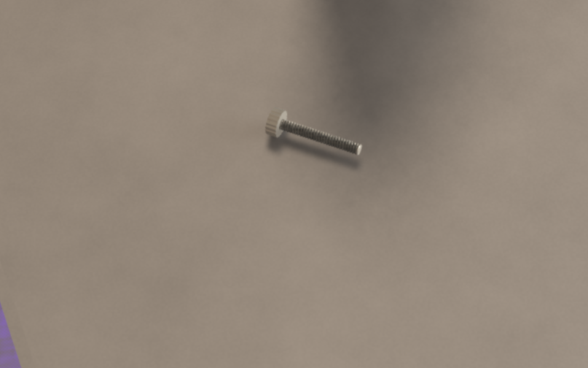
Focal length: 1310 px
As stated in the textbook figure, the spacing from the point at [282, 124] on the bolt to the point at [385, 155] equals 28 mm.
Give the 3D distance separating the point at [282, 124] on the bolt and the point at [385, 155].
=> 28 mm.
